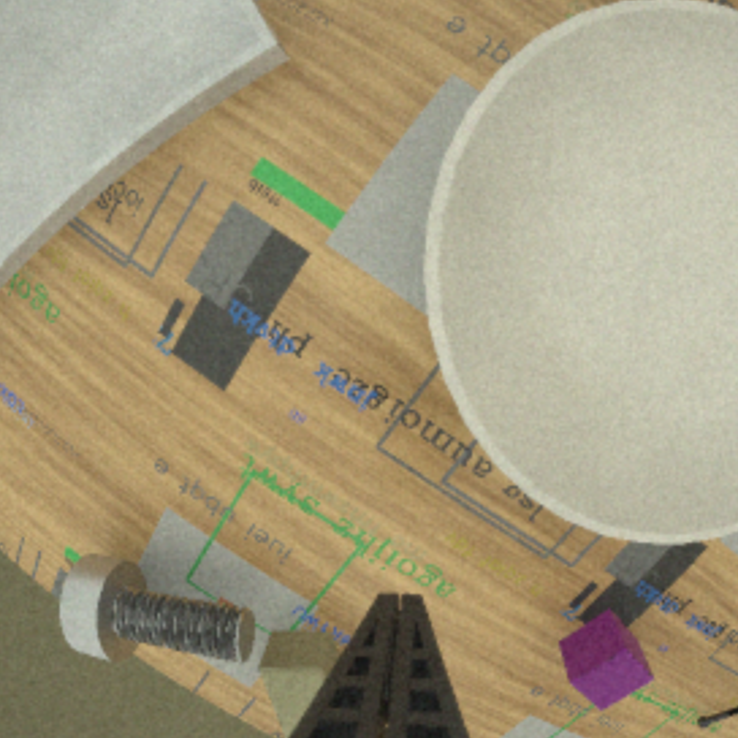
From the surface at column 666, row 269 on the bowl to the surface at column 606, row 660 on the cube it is 12.5 cm.
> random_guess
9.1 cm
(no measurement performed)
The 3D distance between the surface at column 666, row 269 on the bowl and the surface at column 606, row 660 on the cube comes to 12.5 cm.
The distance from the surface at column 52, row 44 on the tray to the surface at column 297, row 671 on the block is 22.7 cm.
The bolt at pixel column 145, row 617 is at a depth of 16.1 cm.
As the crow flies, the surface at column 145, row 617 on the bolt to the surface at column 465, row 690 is 12.3 cm.
